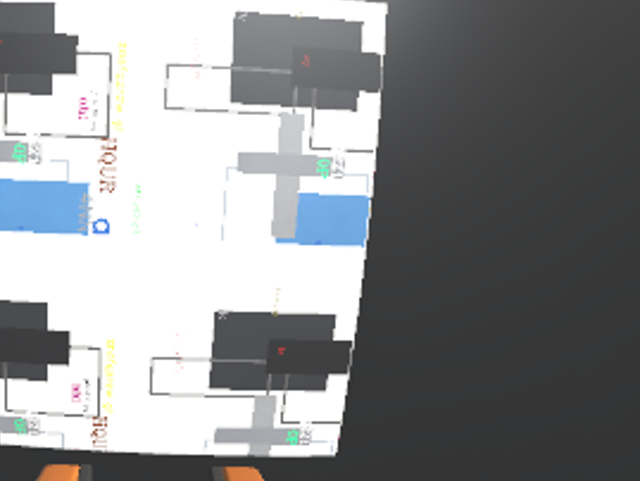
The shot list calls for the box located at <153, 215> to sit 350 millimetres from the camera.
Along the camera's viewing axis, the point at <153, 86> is 269 millimetres out.
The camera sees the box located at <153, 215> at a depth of 282 millimetres.
